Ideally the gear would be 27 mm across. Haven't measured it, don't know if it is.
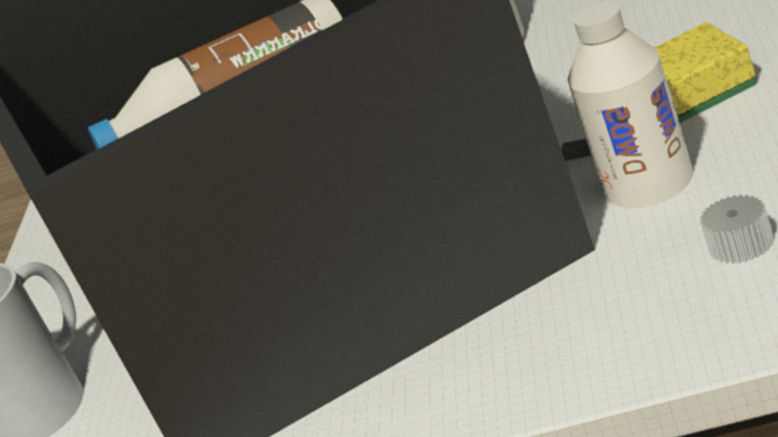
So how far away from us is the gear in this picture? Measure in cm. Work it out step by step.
True size ≈ 3.8 cm
Endpoints: (705, 237), (768, 220)
Size in the image = √((768 - 705)² + (237 - 220)²) = 65 px
Focal length ≈ 1540 px
Distance from the camera = focal length · true size / size in the image = 1540 · 3.8 / 65 = 90.0 cm
